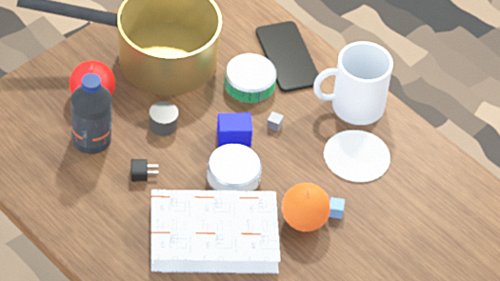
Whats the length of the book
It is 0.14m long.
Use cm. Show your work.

Real span = 14.0 cm (as stated)
So the length is 14.0 cm.
